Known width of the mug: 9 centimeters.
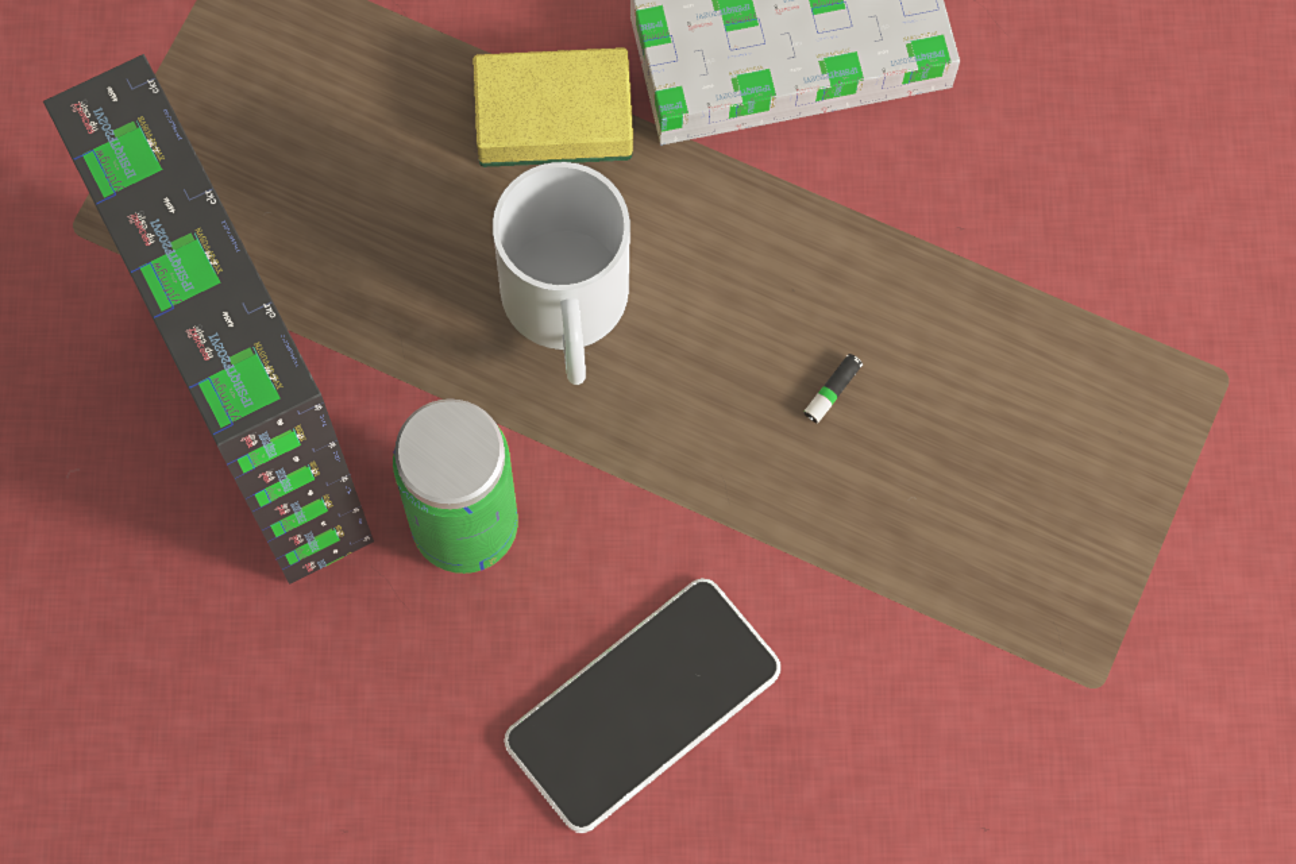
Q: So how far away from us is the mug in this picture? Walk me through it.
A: Physical size = 9.0 cm, as given
Edges: (498, 273), (628, 273)
Apparent size = 628 − 498 = 130 px
Focal length ≈ 2630 px
Depth = focal length × physical size / apparent size = 2630 × 9.0 / 130 = 182.1 cm
